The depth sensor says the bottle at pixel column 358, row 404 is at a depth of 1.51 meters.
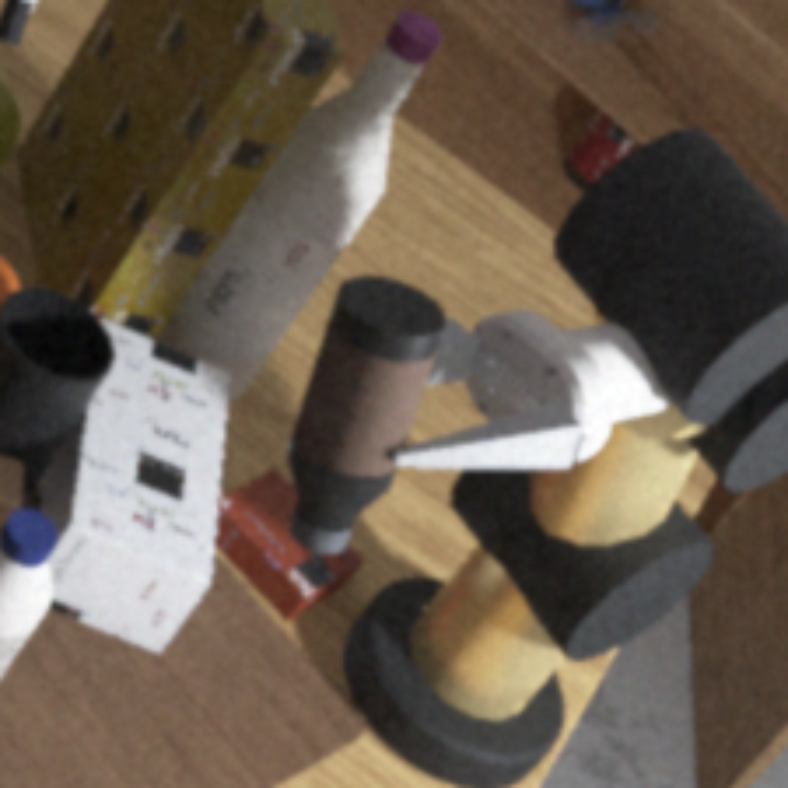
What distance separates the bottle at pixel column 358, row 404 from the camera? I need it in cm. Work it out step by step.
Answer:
Distance ≈ 151.0 cm (from the question)
So the depth is 151.0 cm.
